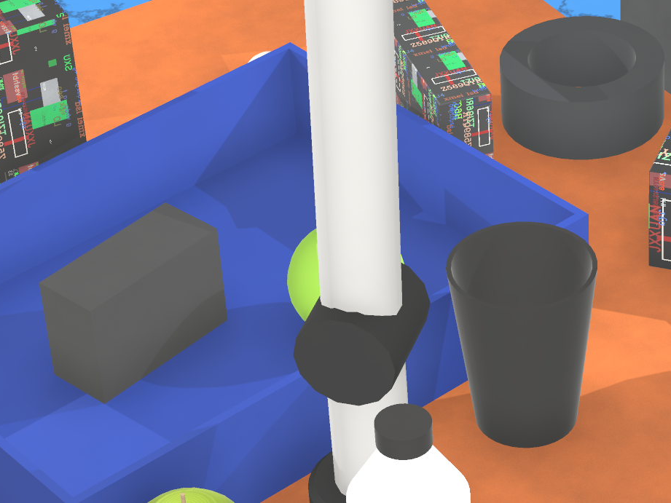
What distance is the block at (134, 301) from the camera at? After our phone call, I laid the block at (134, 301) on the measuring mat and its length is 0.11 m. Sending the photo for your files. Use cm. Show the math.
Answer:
Real span ≈ 11.0 cm (as stated)
Edges: (51, 356), (218, 249)
Span in the image = √((218 − 51)² + (356 − 249)²) = 198 px
Focal length ≈ 2530 px
Depth = focal length × real span / span in the image = 2530 × 11.0 / 198 = 140.6 cm
